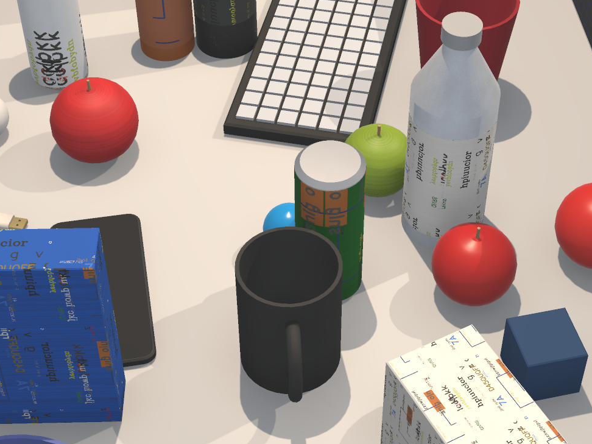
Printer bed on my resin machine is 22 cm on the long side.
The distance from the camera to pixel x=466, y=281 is 97 cm.
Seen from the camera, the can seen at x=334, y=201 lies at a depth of 93 cm.
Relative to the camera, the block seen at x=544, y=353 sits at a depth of 92 cm.
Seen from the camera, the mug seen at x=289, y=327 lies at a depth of 89 cm.
